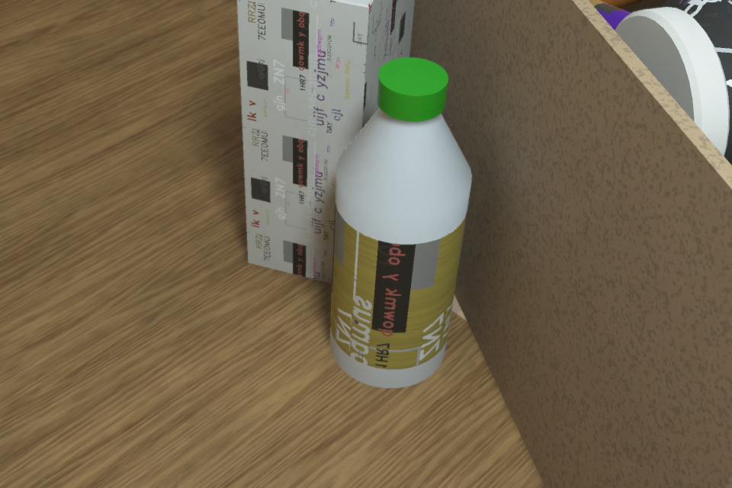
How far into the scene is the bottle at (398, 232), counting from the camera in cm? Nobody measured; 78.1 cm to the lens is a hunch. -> 44.2 centimeters
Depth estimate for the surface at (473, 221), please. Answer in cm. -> 51.6 centimeters
